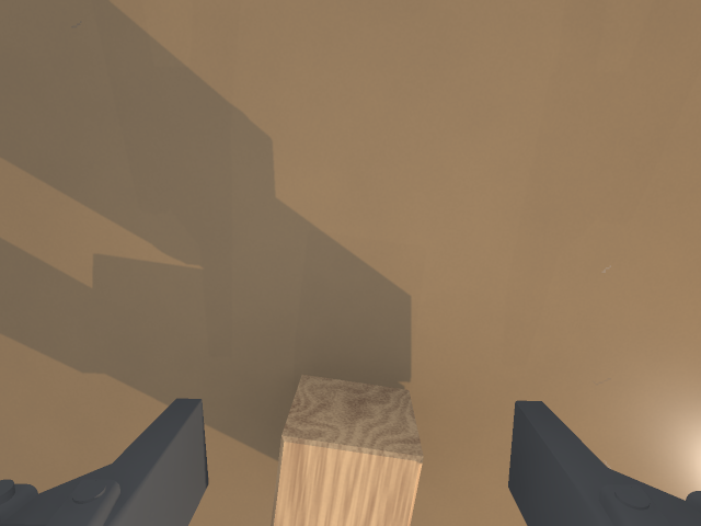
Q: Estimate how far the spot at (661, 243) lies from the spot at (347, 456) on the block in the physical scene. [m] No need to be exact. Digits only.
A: 0.1
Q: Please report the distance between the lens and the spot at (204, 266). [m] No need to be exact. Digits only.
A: 0.11
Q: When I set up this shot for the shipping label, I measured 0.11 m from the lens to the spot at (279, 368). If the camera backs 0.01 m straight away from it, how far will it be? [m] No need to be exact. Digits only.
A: 0.12
